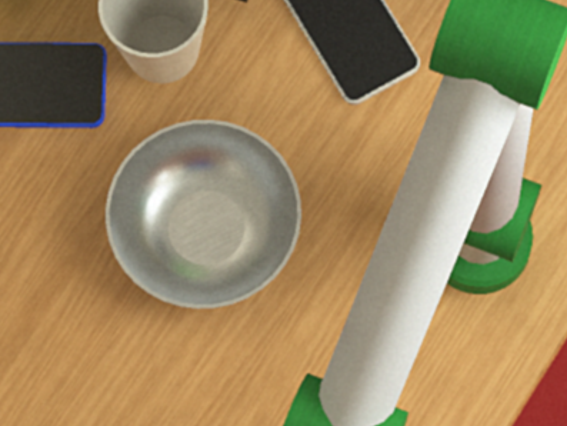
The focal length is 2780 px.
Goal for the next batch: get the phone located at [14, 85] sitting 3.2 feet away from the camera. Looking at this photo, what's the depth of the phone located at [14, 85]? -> around 7.6 feet
